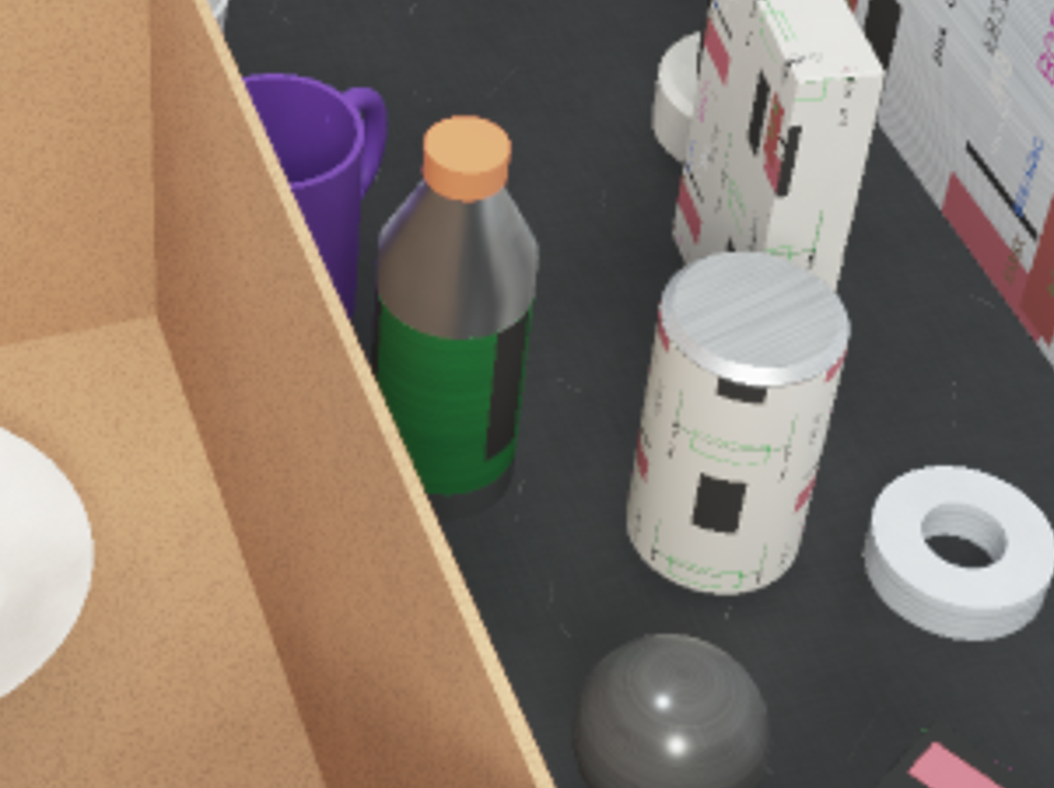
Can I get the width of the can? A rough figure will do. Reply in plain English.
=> About 6 cm across.
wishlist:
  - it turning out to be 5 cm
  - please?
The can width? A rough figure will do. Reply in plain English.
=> Something like 6 cm.
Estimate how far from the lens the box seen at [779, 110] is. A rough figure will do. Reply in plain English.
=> Its depth is about 91 cm.
